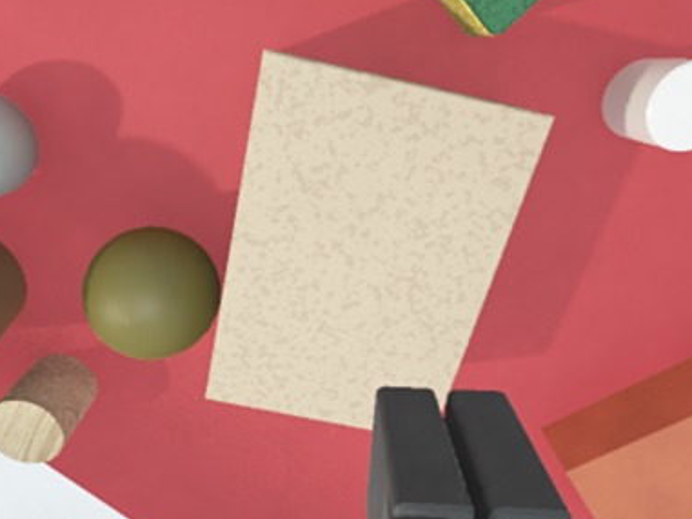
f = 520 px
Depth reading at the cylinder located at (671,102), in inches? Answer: 7.7
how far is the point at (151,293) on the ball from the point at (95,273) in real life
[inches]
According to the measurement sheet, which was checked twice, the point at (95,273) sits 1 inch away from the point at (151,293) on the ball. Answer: 1
